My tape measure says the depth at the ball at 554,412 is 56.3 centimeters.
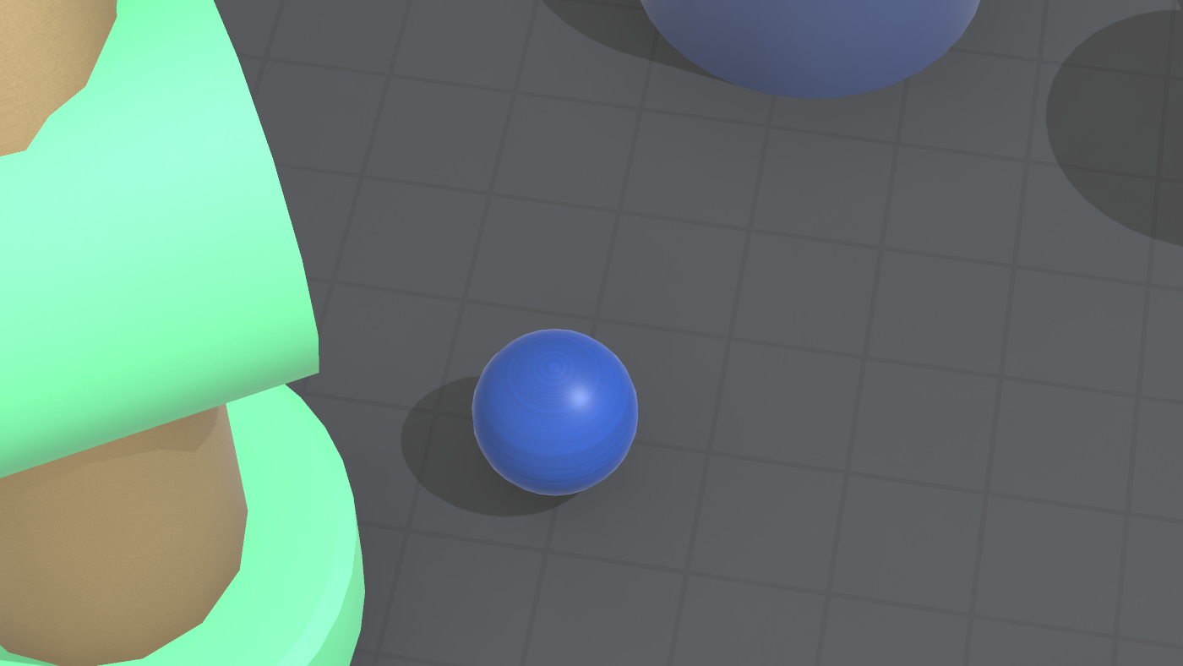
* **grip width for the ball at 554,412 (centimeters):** 3.1
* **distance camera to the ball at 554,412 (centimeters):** 56.3
